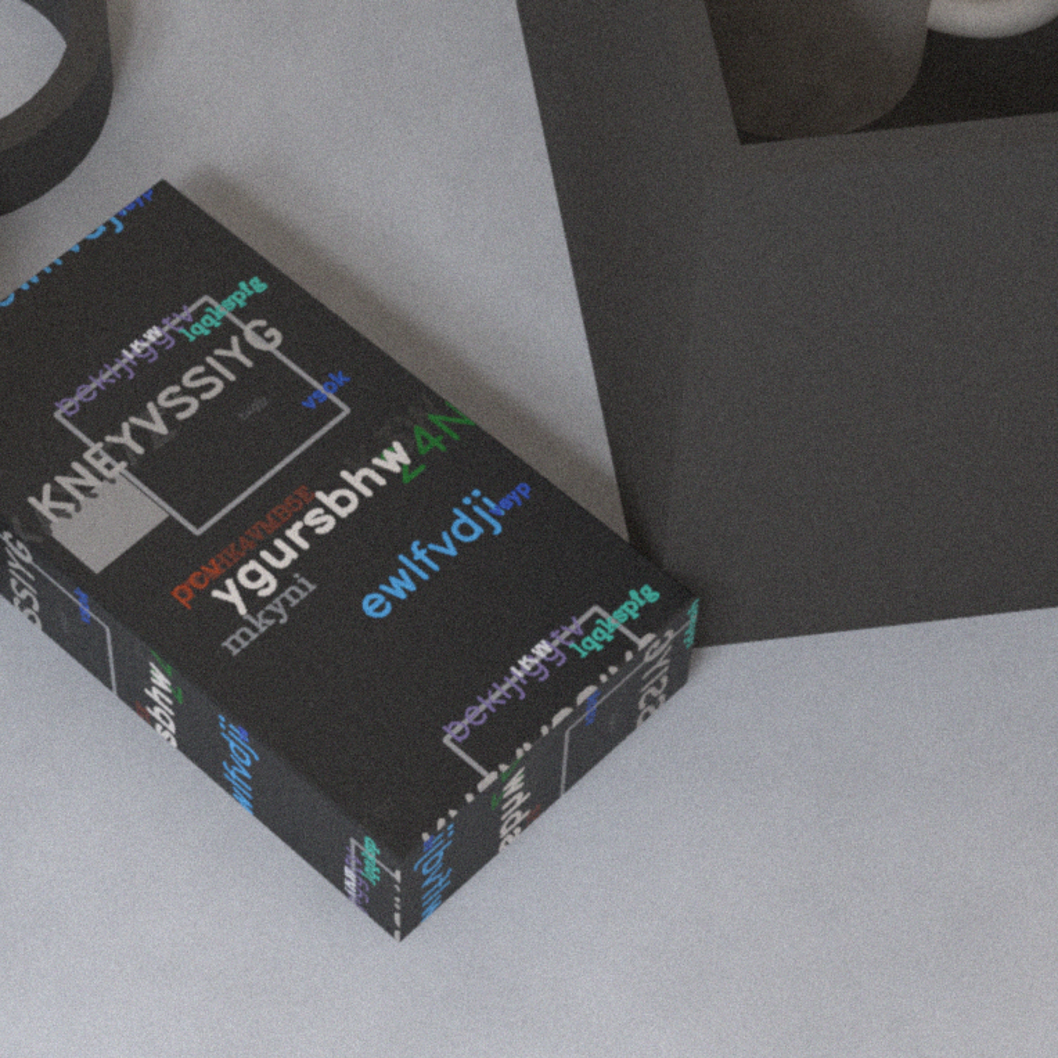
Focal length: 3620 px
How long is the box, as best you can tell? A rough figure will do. 18 cm
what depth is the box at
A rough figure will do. 81 cm
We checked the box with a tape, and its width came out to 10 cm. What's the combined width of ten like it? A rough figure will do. 100 cm
